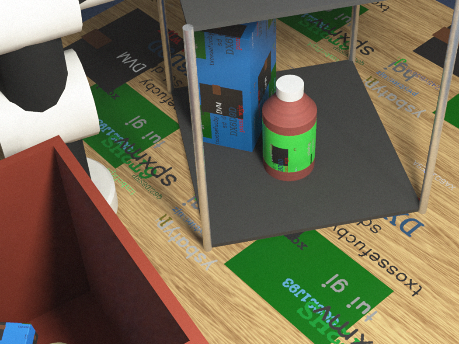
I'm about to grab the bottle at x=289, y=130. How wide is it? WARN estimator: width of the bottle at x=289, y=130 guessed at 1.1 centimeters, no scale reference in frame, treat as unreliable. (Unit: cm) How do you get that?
Depth ≈ 96.7 cm
Opposite edges: (262, 128), (315, 128)
Size in the image = 315 − 262 = 53 px
Focal length ≈ 870 px
Physical size = depth × size in the image ÷ focal length = 96.7 × 53 ÷ 870 = 5.9 cm
